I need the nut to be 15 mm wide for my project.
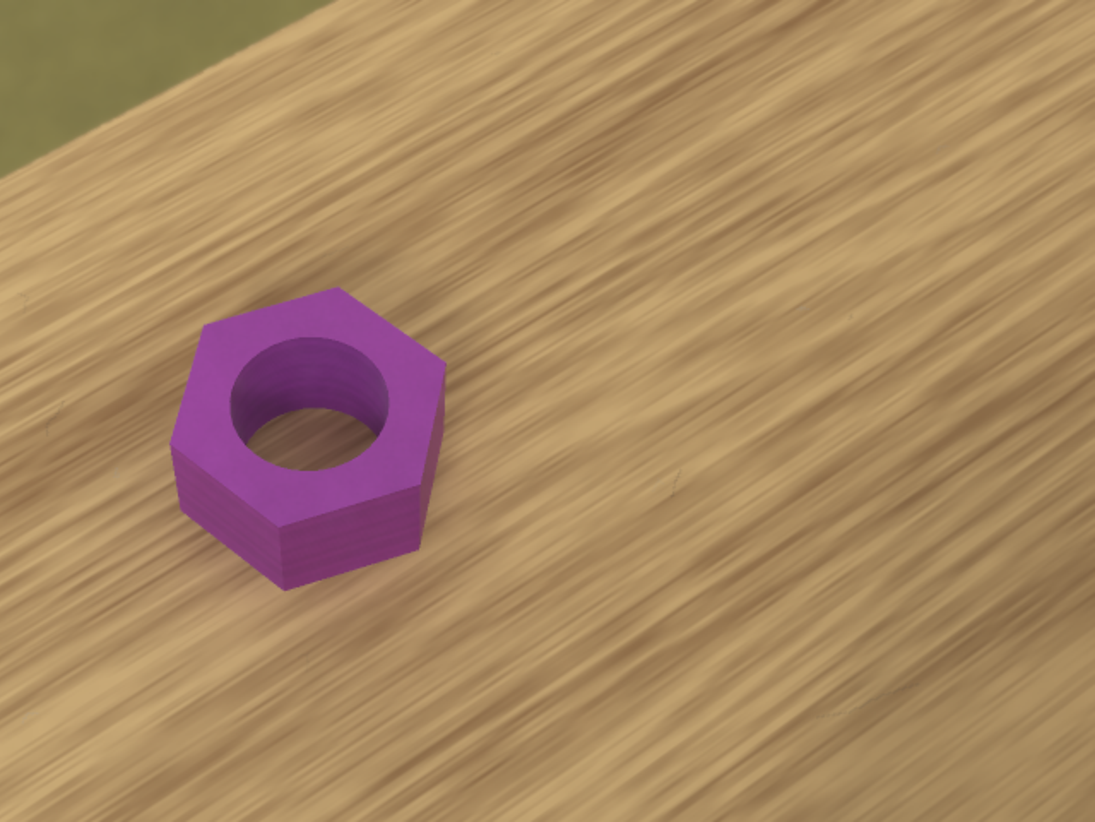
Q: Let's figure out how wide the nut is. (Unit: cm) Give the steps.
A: Distance from the camera ≈ 27.6 cm
Endpoints: (180, 411), (434, 464)
Size in the image = √((434 − 180)² + (464 − 411)²) = 259 px
Focal length ≈ 2190 px
Real size = distance from the camera × size in the image / focal length = 27.6 × 259 / 2190 = 3.3 cm
